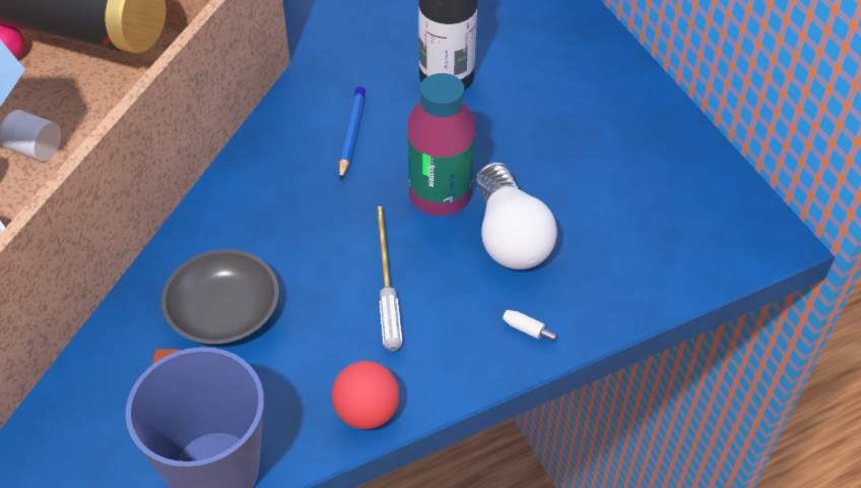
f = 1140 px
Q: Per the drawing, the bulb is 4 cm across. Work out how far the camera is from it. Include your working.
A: Real size ≈ 4.0 cm, as given
Edge pixels: (483, 243), (531, 196)
Apparent size = √((531 − 483)² + (243 − 196)²) = 67 px
Distance = focal length × real size / apparent size = 1140 × 4.0 / 67 = 68.1 cm
